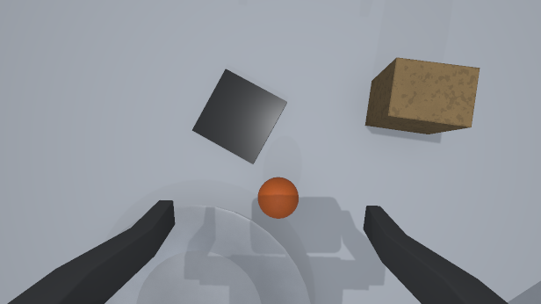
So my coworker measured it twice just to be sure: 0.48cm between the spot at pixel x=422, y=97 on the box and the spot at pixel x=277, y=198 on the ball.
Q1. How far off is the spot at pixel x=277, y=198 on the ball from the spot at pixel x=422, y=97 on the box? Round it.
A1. It looks closer to 14cm, so I'd double-check that 0.48cm.

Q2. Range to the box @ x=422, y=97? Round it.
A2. 21cm

